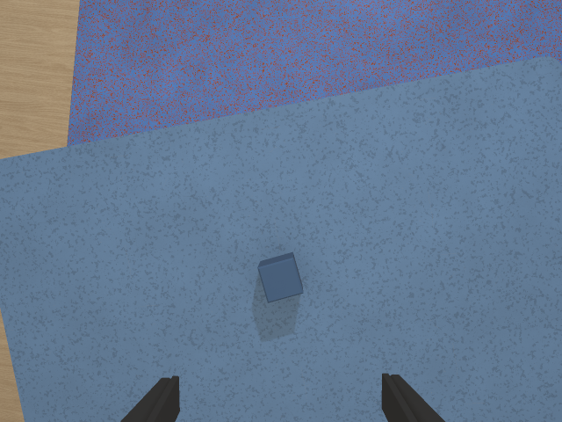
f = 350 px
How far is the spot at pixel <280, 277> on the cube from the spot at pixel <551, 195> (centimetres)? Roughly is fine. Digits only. 28
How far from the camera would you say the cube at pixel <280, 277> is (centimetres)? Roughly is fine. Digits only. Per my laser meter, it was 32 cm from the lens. 32
